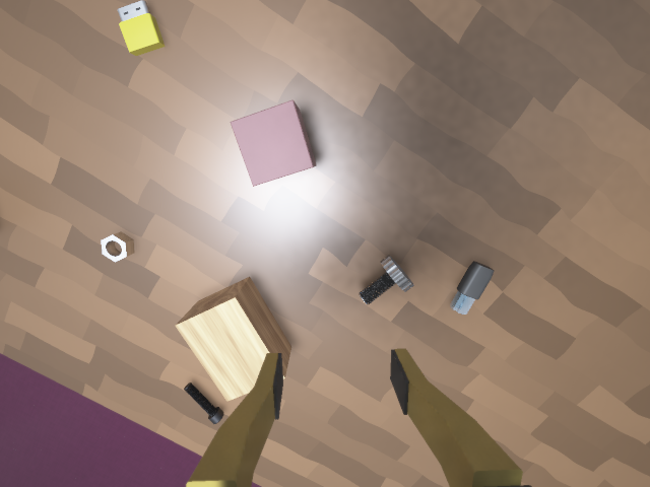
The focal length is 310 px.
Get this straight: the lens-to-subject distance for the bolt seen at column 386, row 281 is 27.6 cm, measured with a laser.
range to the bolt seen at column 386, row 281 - 27.6 cm
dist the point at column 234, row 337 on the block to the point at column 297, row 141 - 17.3 cm
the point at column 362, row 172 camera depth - 27.1 cm
